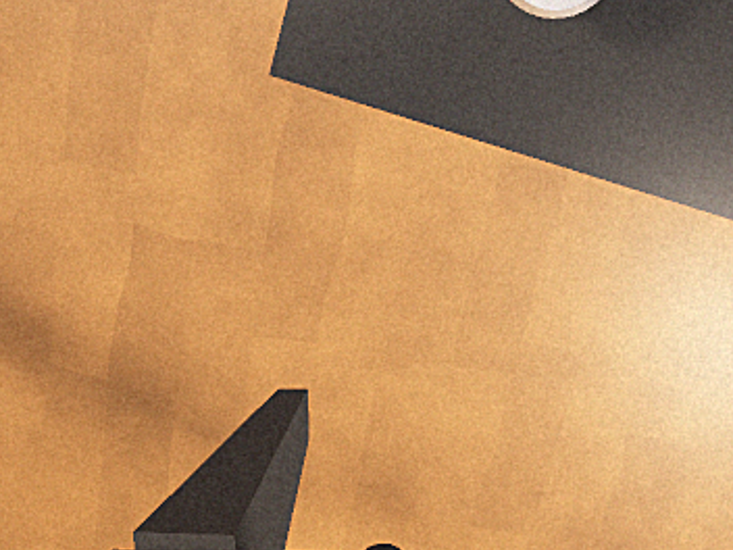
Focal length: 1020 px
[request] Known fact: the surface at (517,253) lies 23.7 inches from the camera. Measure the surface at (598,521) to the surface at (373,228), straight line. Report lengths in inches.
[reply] 9.8 inches
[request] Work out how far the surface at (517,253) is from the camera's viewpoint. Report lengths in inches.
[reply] 23.7 inches
